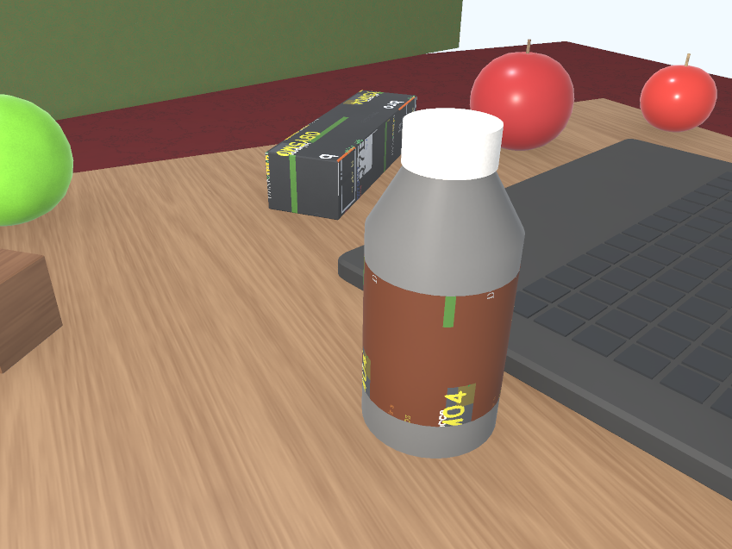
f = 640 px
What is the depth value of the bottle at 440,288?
19 cm
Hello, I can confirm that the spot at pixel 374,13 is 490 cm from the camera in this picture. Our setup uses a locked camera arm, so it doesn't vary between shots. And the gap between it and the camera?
490 cm
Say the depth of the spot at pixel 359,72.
476.3 cm
